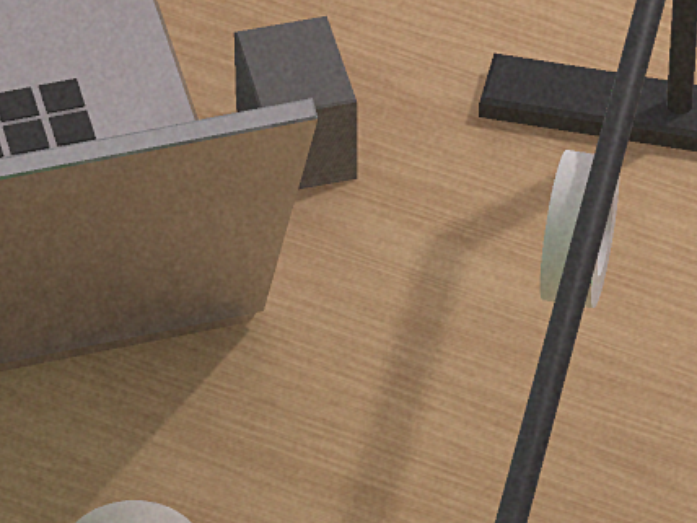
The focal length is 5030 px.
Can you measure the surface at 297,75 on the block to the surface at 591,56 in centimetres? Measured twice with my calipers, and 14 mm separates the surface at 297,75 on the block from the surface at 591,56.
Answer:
It looks closer to 14 centimetres, so I'd double-check that 14 mm.
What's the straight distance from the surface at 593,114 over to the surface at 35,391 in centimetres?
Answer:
around 26 centimetres
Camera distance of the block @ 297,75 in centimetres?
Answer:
around 200 centimetres
